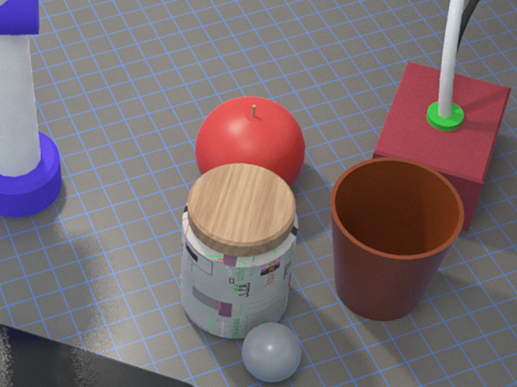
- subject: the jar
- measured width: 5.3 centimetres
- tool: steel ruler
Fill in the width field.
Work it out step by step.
Physical span = 5.3 cm, as given
Answer: 5.3 cm
